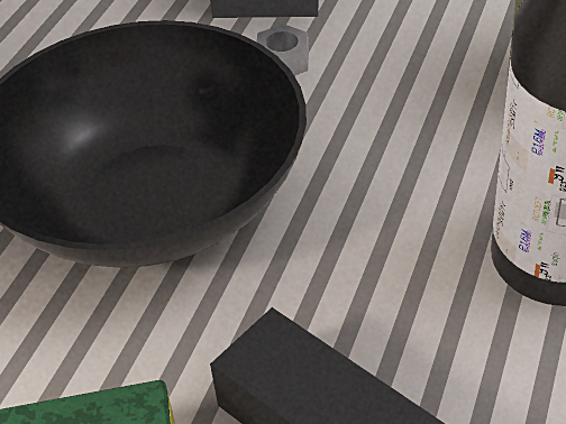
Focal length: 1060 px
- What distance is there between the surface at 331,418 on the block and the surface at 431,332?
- 7.2 cm.
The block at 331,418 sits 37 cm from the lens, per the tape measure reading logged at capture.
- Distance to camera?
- 37 cm.
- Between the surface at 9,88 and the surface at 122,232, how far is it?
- 8.4 cm.
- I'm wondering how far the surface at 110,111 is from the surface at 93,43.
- 3.3 cm.
